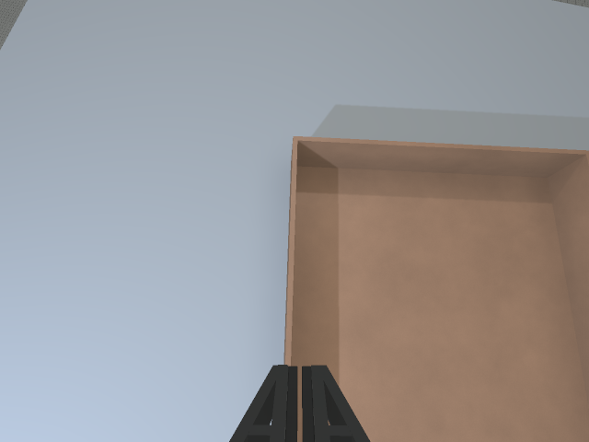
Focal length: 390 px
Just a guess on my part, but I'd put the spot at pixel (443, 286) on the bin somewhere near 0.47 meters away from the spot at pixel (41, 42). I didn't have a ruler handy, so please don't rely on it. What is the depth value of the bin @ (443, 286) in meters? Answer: The depth is 0.367 meters.
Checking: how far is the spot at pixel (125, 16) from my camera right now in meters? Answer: Its depth is about 0.447 meters.
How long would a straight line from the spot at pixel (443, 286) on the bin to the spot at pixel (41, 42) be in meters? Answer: 0.5 meters or so.
